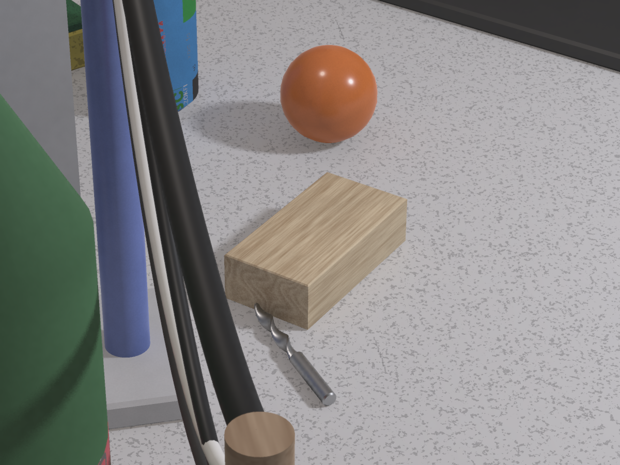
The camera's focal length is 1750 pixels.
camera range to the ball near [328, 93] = 99 centimeters
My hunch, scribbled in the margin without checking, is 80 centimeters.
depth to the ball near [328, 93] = 99 centimeters
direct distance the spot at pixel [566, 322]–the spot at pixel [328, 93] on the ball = 20 centimeters
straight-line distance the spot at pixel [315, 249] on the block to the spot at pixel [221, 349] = 40 centimeters
